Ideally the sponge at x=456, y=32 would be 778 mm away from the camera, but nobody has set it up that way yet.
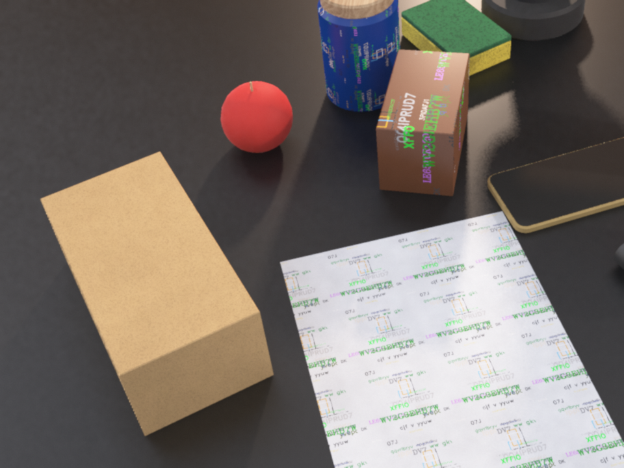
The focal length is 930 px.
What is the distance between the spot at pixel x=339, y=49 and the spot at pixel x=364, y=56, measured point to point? 26 mm
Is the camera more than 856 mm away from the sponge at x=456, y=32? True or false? true
